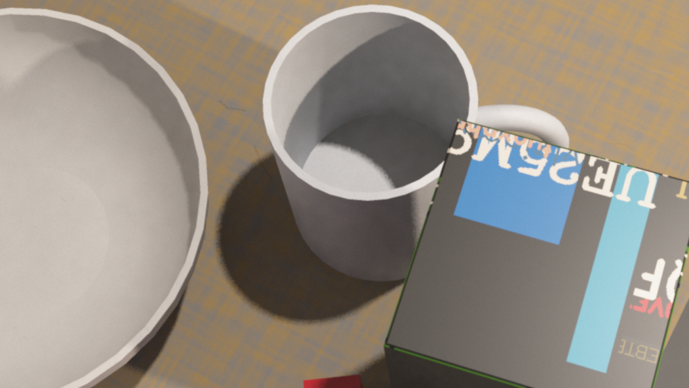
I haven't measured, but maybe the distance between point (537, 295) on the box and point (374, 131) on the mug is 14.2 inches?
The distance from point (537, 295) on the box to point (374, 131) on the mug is 9.4 inches.
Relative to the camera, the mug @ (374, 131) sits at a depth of 22.8 inches.
